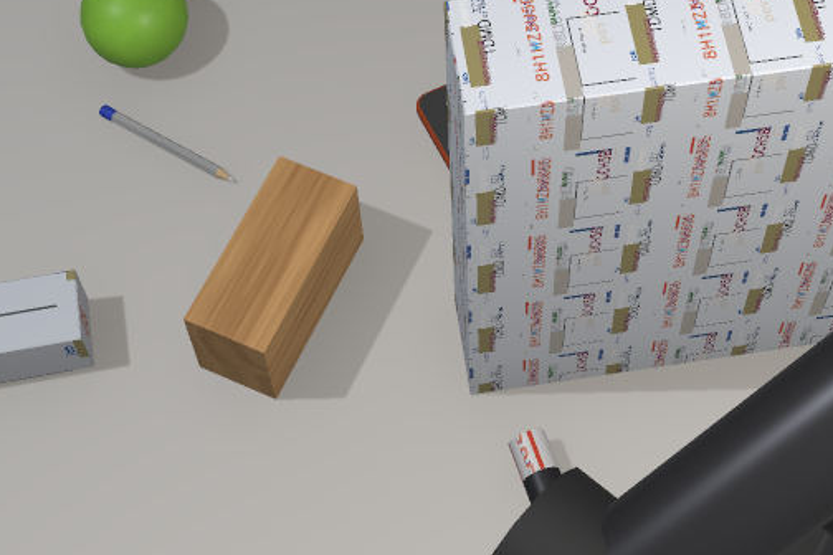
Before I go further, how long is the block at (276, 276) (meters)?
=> Approx. 0.125 m.
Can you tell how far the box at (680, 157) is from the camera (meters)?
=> Approx. 0.793 m.
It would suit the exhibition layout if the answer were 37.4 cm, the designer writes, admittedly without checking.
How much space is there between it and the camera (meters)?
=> Approx. 0.793 m.
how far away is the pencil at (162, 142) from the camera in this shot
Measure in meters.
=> Approx. 1.062 m.
